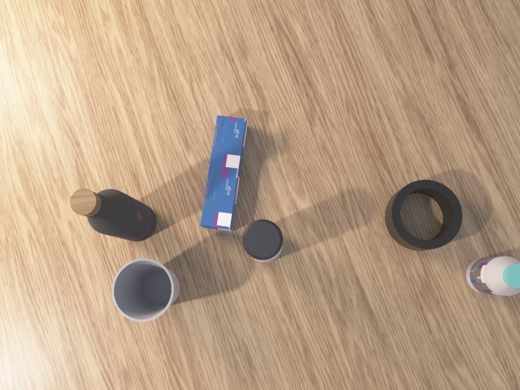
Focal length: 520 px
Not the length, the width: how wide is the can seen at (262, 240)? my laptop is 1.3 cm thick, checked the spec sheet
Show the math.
Distance ≈ 66.6 cm
Endpoints: (242, 240), (282, 240)
Size in the image = 282 - 242 = 40 px
Real size = distance × size in the image / focal length = 66.6 × 40 / 520 = 5.1 cm
